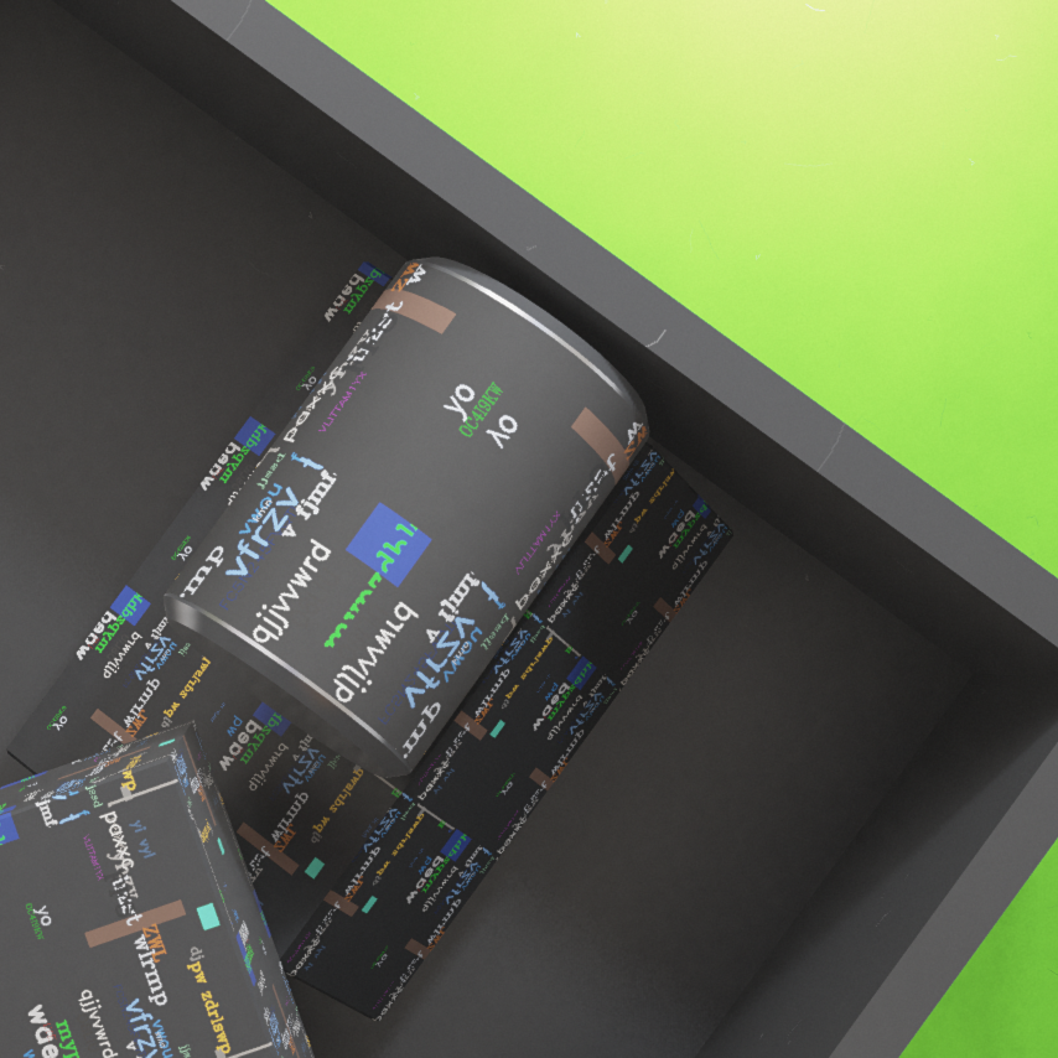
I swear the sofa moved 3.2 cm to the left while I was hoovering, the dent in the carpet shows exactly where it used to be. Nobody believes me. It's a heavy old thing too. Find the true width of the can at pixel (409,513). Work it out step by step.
Depth ≈ 89.1 cm
Edges: (287, 423), (533, 599)
Span in the image = √((533 - 287)² + (599 - 423)²) = 302 px
Focal length ≈ 3690 px
True span = depth × span in the image / focal length = 89.1 × 302 / 3690 = 7.3 cm
